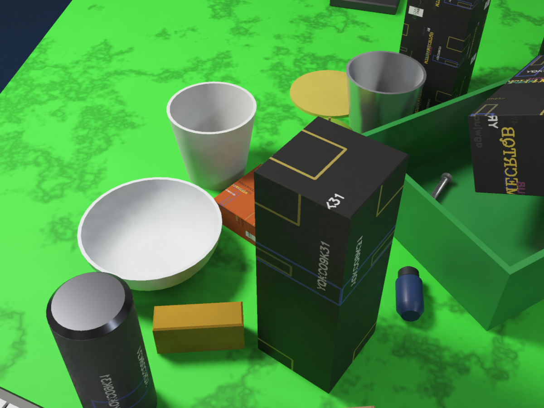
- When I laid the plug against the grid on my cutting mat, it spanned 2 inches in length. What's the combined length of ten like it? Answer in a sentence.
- That comes to 20 inches.
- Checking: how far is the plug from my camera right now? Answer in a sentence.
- The camera is 21.5 inches from the plug.
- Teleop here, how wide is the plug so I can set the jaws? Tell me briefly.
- 0.9 inches
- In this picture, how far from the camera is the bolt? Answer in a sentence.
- The depth is 26.1 inches.
